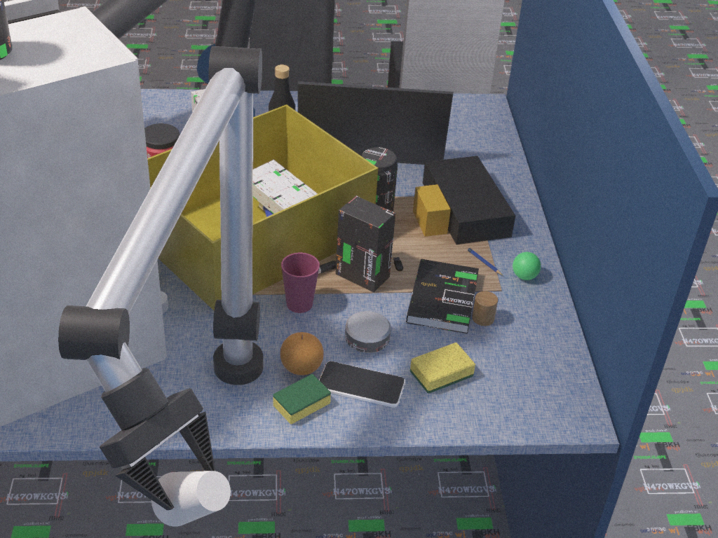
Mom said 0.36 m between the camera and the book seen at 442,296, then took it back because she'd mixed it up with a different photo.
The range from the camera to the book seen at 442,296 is 1.99 m.
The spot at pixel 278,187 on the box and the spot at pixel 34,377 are 0.66 m apart.
